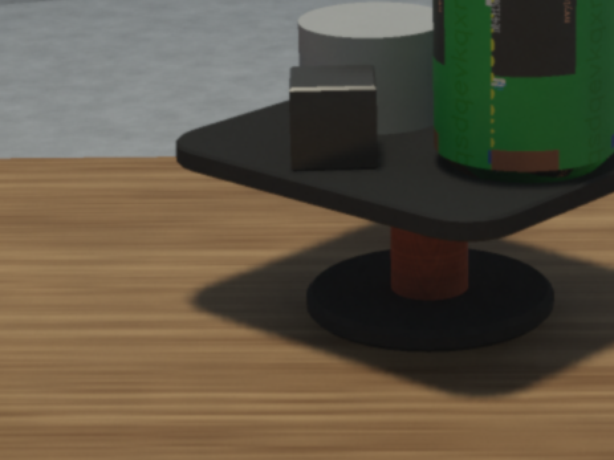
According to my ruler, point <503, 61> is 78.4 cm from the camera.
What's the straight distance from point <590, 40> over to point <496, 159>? ~5.5 cm
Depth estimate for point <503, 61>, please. 78.4 cm
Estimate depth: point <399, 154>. ~84.3 cm
